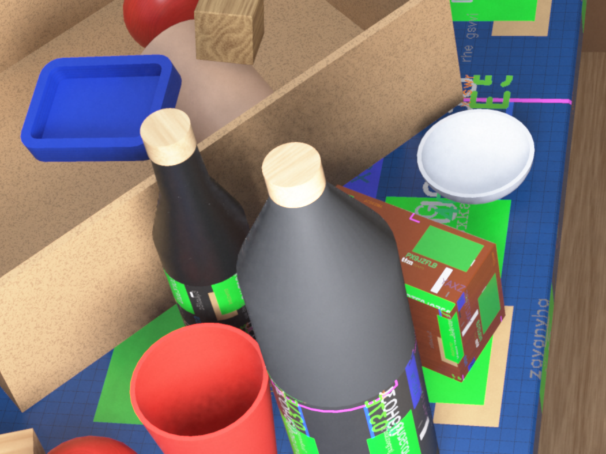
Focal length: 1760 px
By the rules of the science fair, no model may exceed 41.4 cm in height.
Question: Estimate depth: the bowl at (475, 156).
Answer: Close to 128 cm.

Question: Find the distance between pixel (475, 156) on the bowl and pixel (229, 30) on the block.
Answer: roughly 20.1 cm

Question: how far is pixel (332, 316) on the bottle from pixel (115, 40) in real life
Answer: Straight line: 56.5 cm.

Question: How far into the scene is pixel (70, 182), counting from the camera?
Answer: Close to 133.3 cm.

